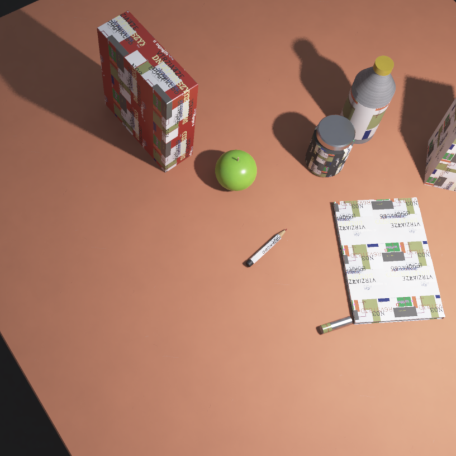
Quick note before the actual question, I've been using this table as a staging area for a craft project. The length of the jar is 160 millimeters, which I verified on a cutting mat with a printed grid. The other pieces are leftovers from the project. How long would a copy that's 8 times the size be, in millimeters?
Going by the figure you gave, it's 1280 millimeters.
